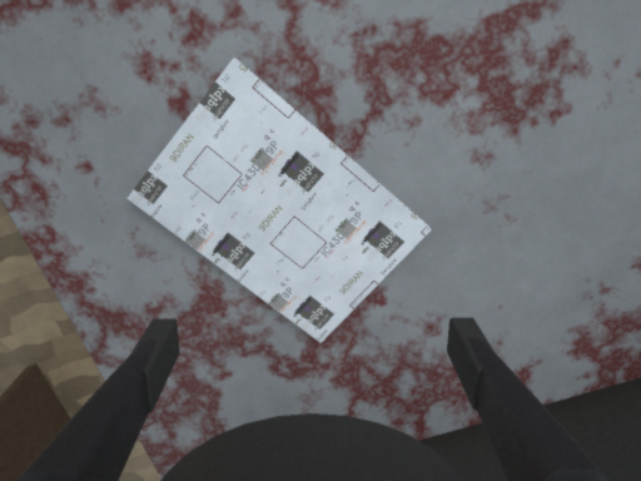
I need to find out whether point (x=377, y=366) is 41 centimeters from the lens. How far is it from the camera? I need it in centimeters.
49.6
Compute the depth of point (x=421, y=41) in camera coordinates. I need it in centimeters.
39.9
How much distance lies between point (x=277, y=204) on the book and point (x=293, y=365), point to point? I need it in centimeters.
15.9
